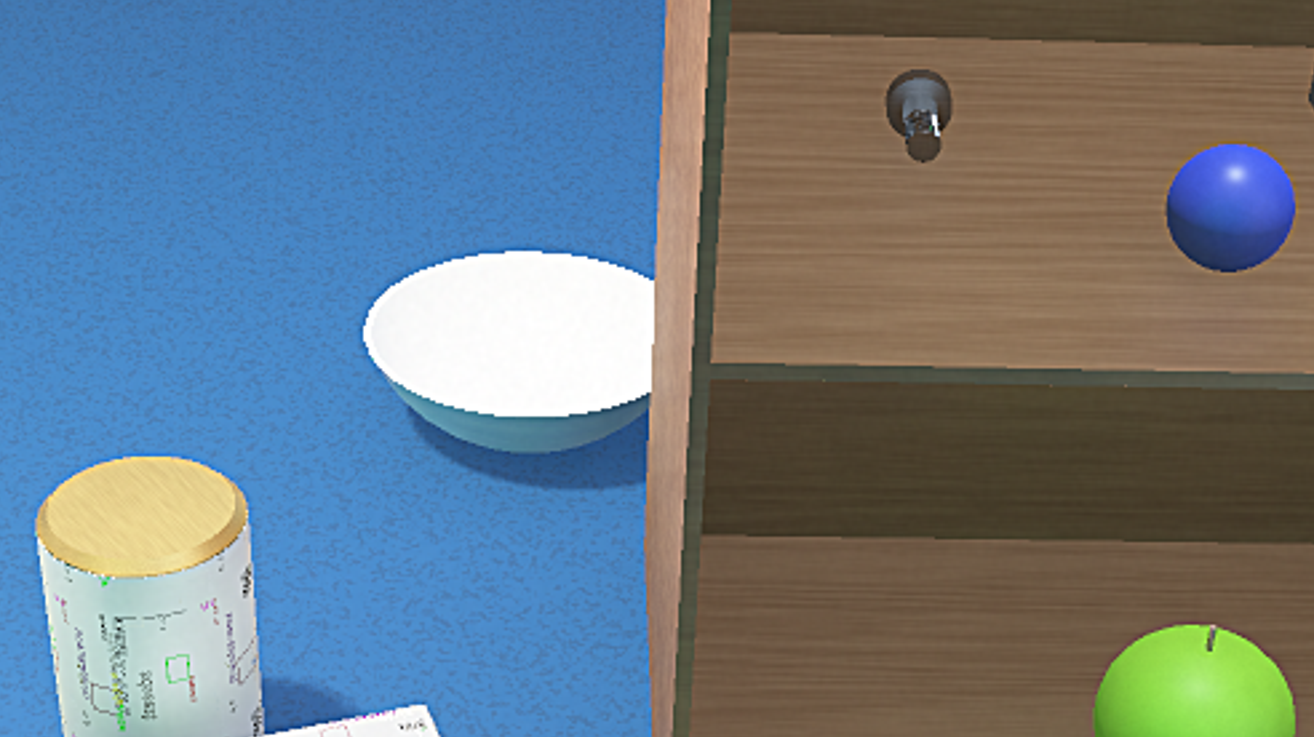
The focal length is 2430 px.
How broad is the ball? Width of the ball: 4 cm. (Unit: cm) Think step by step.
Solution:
True span = 4.0 cm (from the question)
There's nothing to calculate: the width is 4.0 cm.
